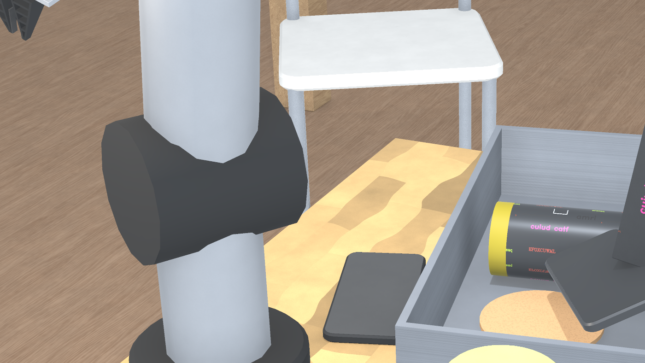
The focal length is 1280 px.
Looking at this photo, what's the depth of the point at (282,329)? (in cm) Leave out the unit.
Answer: 99.7
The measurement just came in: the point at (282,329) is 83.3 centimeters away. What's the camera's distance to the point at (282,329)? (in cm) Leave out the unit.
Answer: 83.3
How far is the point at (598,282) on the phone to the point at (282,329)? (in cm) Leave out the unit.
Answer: 20.6
